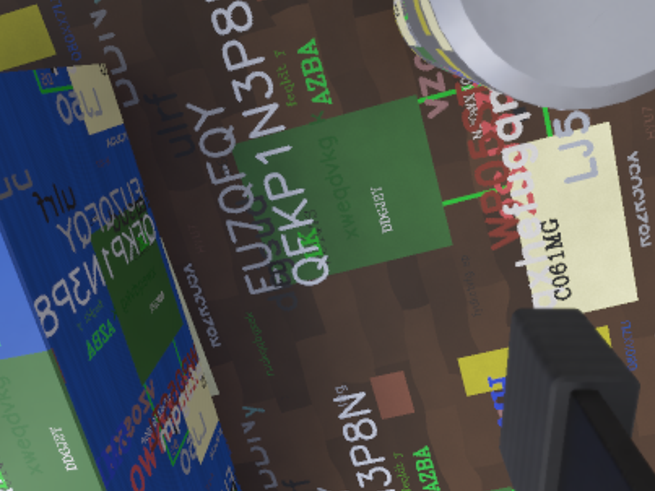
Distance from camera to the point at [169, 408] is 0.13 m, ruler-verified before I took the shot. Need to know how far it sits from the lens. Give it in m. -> 0.13 m
